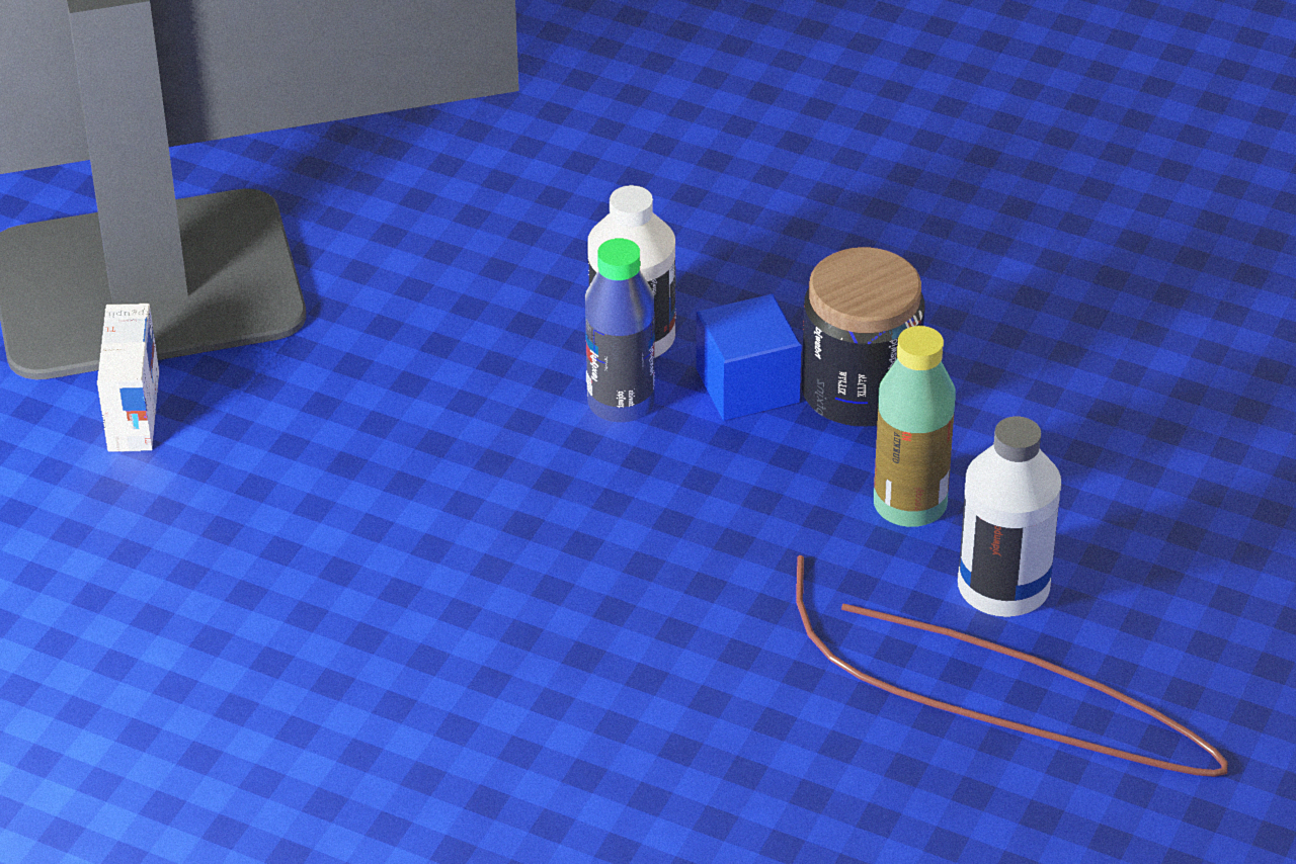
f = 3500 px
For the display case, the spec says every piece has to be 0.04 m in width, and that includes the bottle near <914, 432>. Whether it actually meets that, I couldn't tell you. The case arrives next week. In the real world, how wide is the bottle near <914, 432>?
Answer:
about 0.05 m
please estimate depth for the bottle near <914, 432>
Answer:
about 2.36 m
